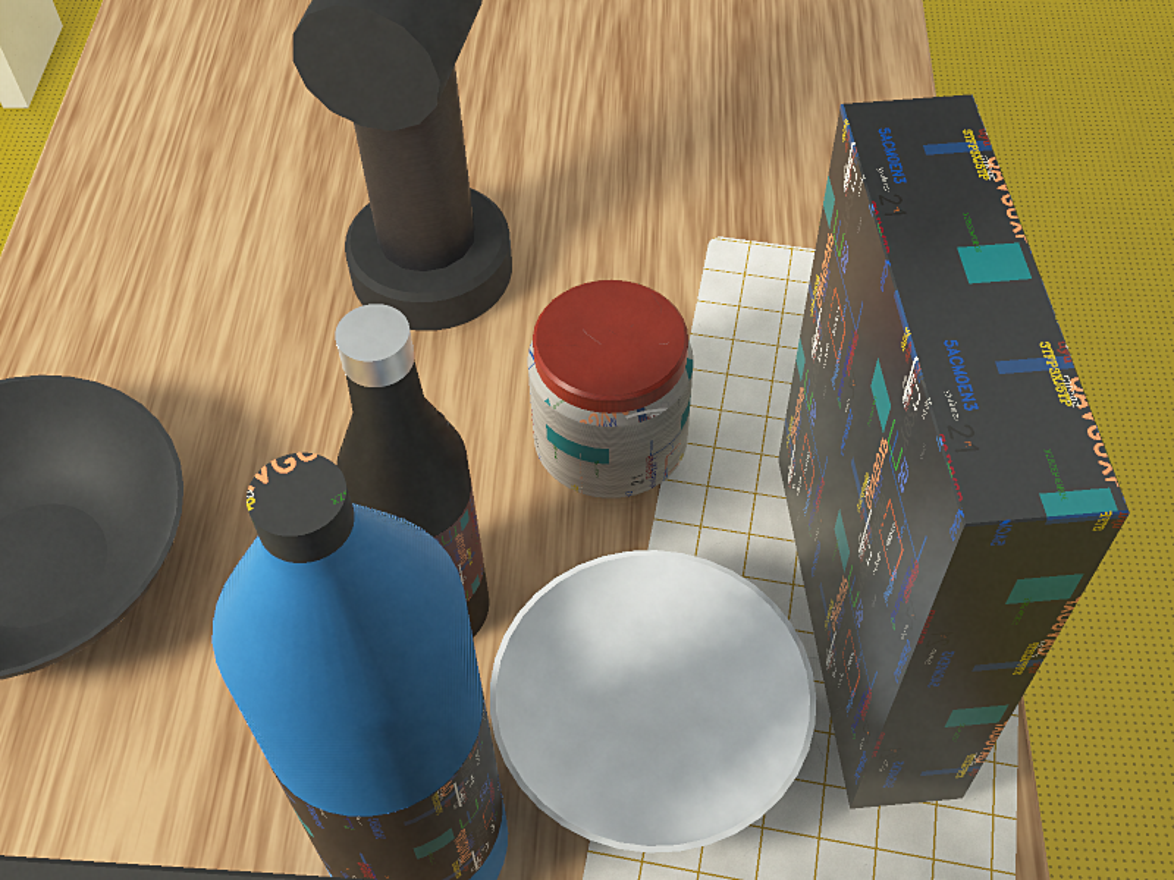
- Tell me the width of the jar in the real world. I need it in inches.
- Approximately 3.3 inches.
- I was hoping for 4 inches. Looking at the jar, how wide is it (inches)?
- Approximately 3.3 inches.
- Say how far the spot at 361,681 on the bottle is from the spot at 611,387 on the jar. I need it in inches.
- Approximately 11.5 inches.
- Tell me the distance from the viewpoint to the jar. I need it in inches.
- Approximately 27.6 inches.
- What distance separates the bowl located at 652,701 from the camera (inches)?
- Approximately 27.5 inches.
